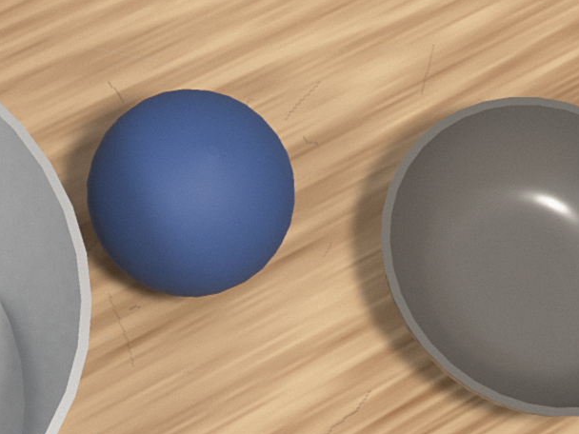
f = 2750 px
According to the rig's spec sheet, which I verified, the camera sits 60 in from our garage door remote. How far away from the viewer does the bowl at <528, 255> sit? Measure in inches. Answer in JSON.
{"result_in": 36.7}

